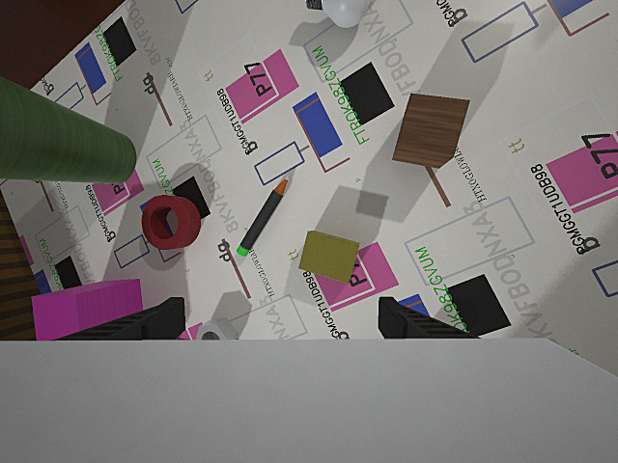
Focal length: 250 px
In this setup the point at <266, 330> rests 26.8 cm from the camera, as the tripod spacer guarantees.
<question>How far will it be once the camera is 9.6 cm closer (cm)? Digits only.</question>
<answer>17.2</answer>
